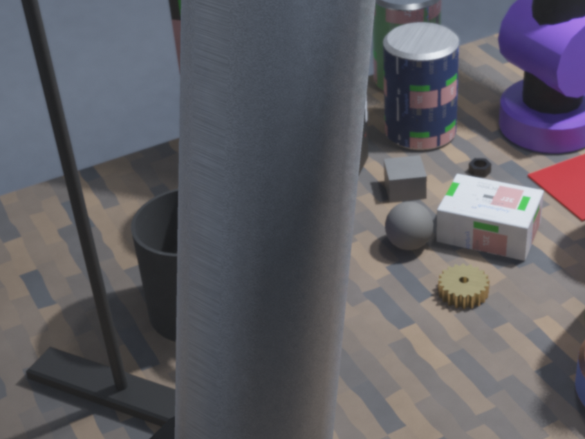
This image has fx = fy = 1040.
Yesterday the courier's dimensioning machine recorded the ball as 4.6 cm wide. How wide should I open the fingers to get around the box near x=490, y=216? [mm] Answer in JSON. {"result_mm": 99}
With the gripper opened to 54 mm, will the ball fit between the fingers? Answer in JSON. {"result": true}
